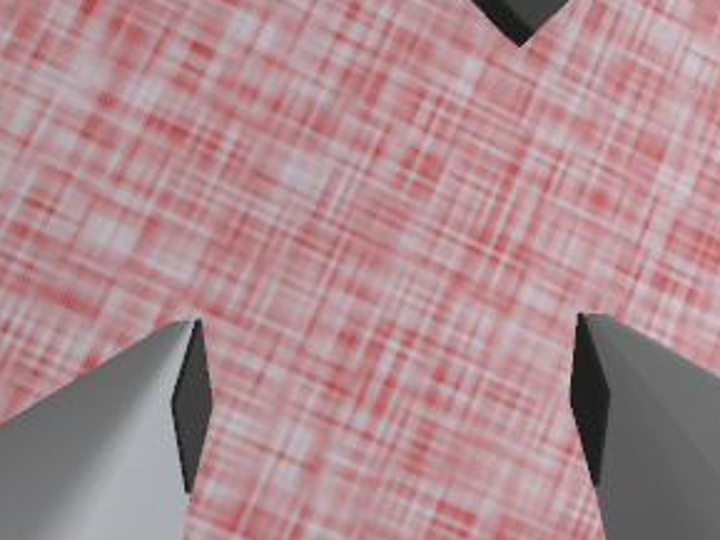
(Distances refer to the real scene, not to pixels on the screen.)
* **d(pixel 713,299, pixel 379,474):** 4 inches
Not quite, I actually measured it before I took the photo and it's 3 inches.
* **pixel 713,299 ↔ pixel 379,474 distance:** 3 inches
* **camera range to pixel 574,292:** 7 inches
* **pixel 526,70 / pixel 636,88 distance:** 1 inch
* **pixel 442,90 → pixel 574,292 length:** 2 inches
